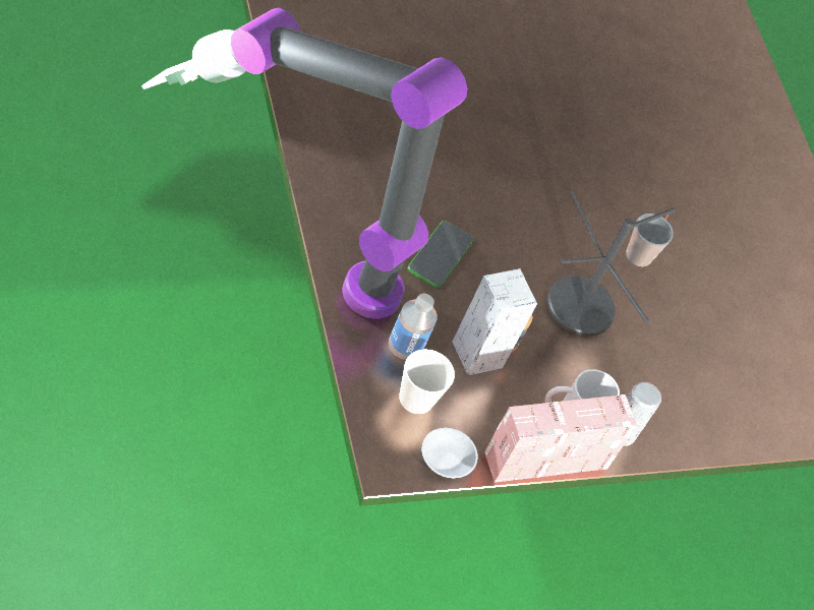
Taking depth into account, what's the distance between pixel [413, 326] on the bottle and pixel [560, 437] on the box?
1 ft
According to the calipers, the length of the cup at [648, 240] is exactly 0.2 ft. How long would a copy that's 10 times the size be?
2 ft
